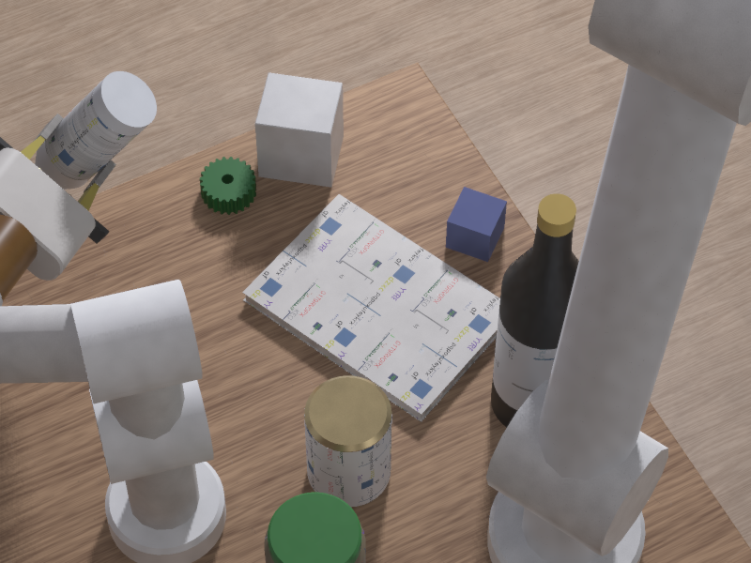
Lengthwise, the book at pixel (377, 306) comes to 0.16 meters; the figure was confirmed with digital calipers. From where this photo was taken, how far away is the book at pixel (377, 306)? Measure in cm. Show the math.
Actual span ≈ 16.0 cm (given)
Opposite edges: (290, 244), (470, 367)
Apparent span = √((470 − 290)² + (367 − 244)²) = 218 px
Focal length ≈ 2130 px
Depth = focal length × actual span / apparent span = 2130 × 16.0 / 218 = 156.3 cm
